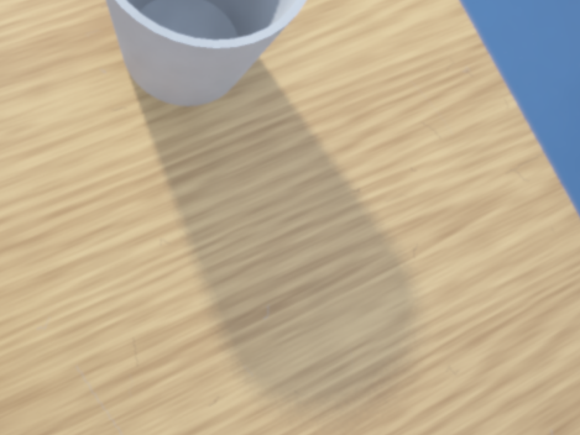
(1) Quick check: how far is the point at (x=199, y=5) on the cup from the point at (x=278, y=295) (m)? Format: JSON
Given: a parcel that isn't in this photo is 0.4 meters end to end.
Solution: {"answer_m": 0.14}
